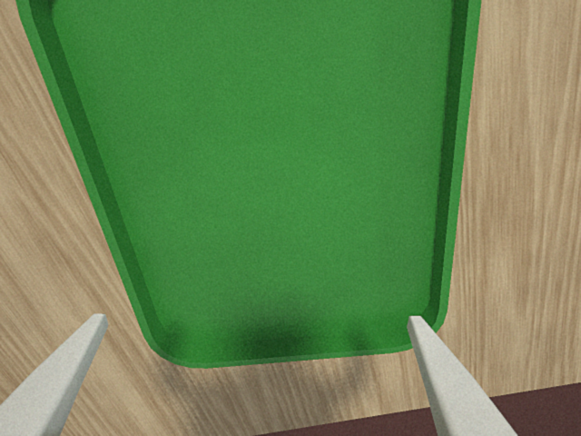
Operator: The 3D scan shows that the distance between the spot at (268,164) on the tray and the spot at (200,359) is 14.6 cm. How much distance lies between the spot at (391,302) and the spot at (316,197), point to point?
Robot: 9.5 cm
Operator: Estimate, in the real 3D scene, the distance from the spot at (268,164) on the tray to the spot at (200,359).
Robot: Using the given value, 14.6 cm.
